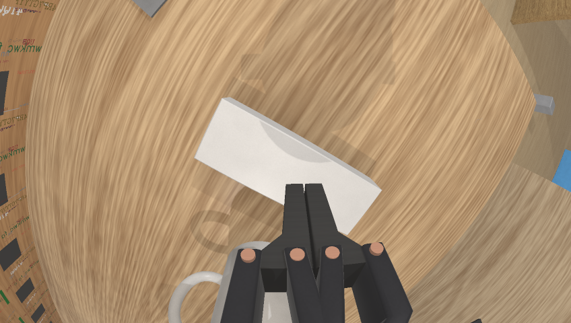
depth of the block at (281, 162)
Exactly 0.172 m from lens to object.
0.172 m.

